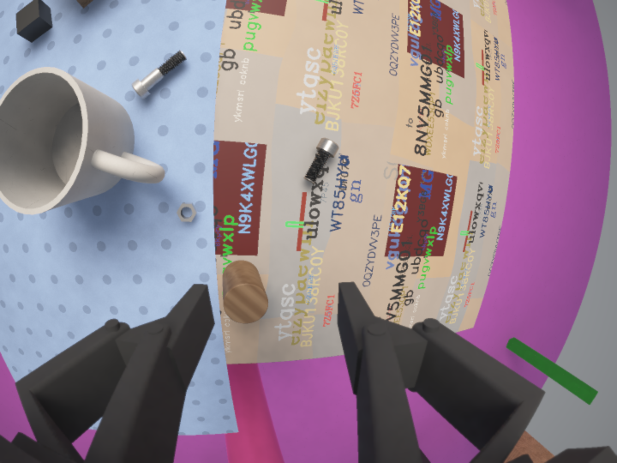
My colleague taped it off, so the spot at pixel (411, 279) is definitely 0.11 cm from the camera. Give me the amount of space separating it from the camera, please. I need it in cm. It looks closer to 27.1 cm, so I'd double-check that 0.11 cm.
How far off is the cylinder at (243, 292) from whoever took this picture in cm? Close to 17.3 cm.
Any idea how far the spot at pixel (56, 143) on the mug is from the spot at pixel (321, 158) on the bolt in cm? It's about 20.8 cm.
